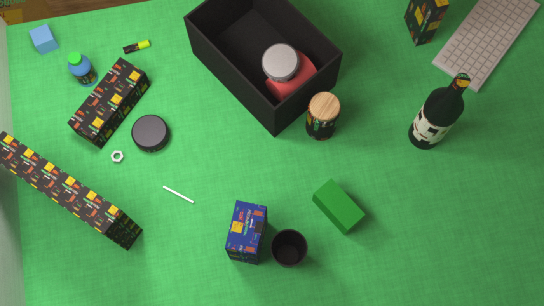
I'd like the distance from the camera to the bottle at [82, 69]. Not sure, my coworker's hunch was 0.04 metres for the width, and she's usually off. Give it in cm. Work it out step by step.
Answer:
Physical size ≈ 5.1 cm
Opposite edges: (73, 75), (91, 62)
Size in the image = √((91 - 73)² + (75 - 62)²) = 22 px
Focal length ≈ 600 px
Distance = focal length × physical size / size in the image = 600 × 5.1 / 22 = 139.1 cm
